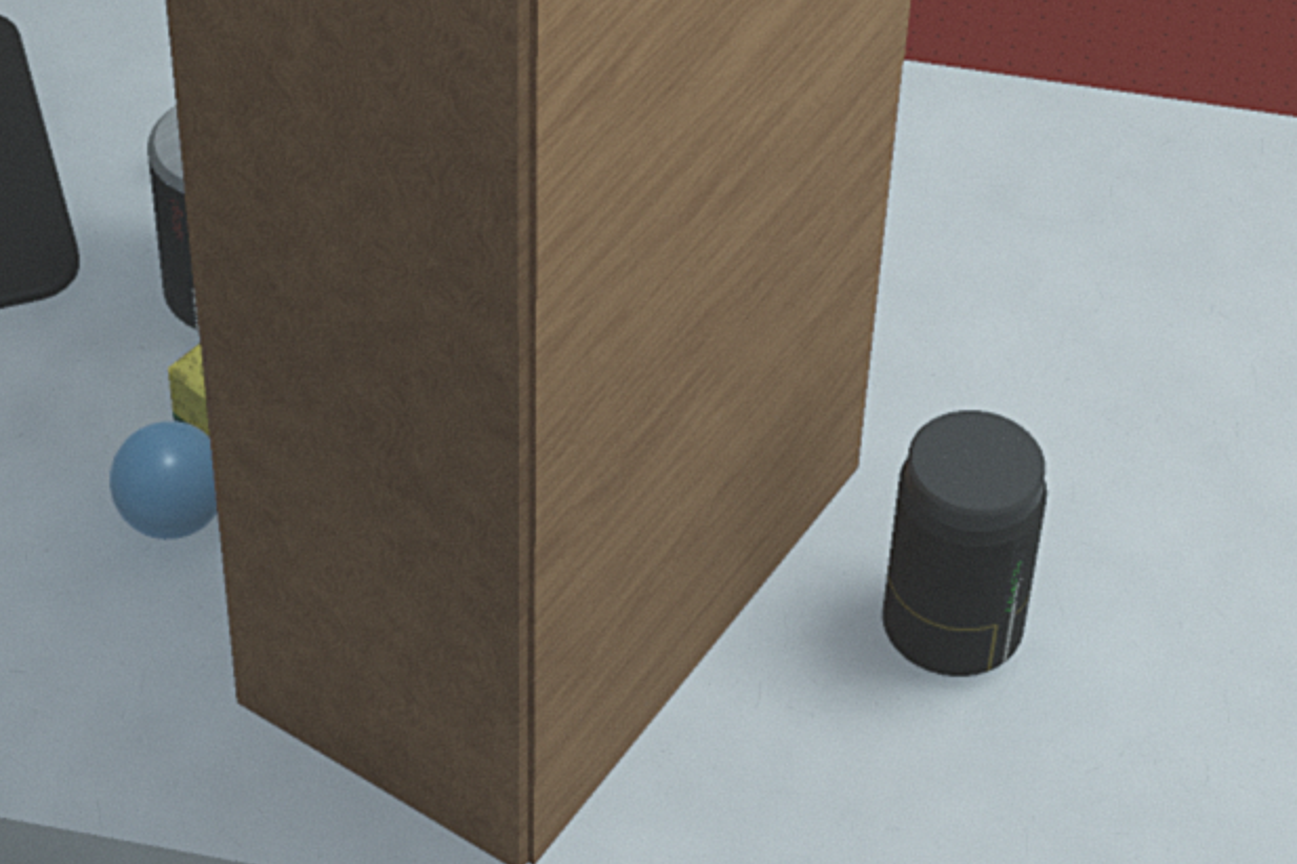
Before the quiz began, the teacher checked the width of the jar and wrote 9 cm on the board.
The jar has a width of 9 cm.
